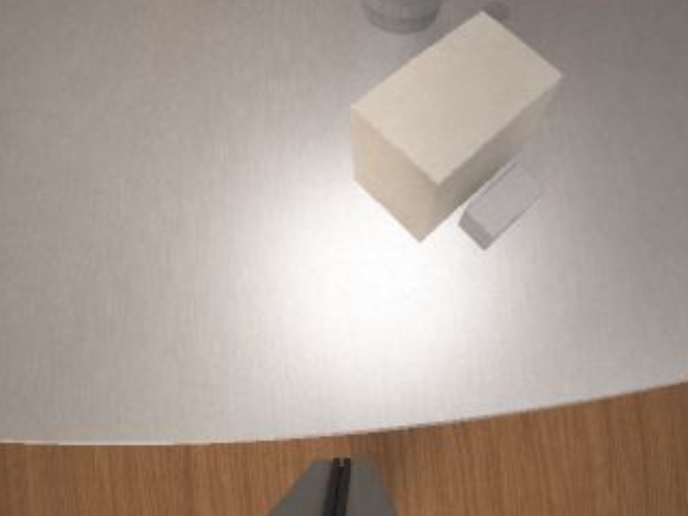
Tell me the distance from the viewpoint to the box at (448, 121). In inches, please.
9in
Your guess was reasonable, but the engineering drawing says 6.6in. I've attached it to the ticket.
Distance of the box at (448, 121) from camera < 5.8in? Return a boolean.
false
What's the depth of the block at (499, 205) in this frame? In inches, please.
8in
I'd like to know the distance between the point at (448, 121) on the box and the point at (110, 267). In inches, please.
6.5in
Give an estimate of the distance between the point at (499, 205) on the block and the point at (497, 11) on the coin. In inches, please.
5.1in
